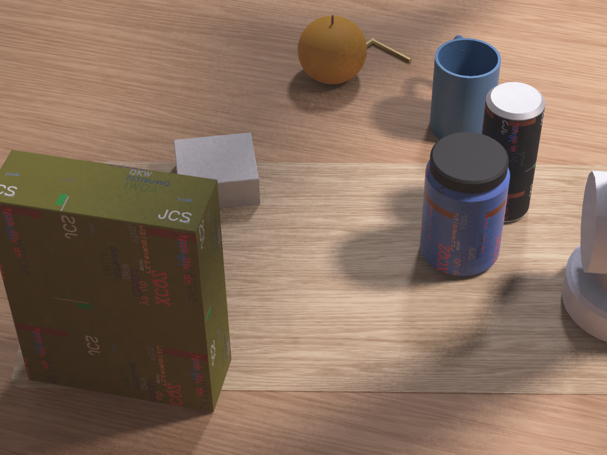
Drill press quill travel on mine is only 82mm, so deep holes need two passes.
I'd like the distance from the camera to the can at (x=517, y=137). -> Somewhere near 1124mm.
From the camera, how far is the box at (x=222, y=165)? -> Close to 1215mm.
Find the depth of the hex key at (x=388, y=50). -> Somewhere near 1396mm.
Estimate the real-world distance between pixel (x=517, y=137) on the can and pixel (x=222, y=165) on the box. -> I get 285mm.
